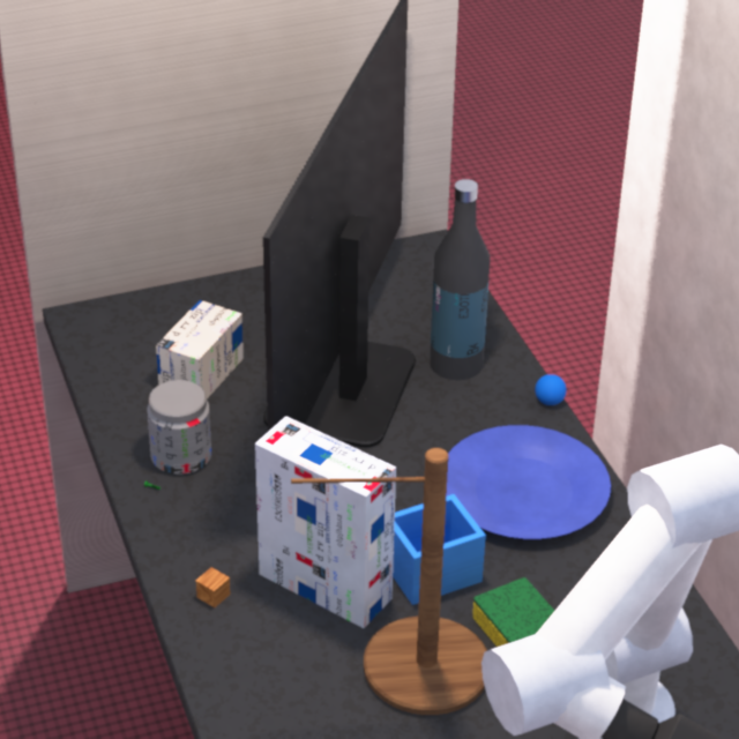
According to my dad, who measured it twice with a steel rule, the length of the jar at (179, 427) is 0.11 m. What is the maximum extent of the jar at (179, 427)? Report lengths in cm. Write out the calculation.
True span ≈ 11.0 cm, as given
Answer: 11.0 cm
